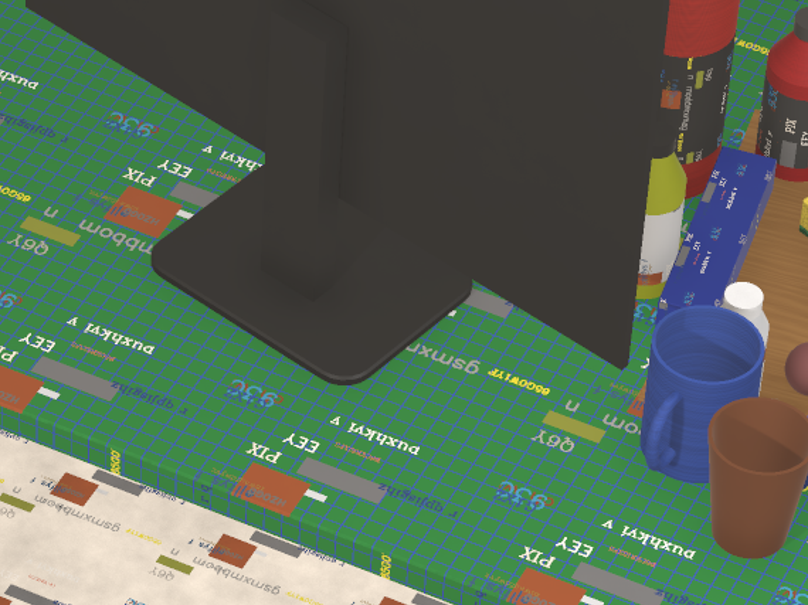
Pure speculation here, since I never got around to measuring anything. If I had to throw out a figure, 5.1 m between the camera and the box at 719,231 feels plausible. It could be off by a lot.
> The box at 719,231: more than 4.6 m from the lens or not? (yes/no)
no
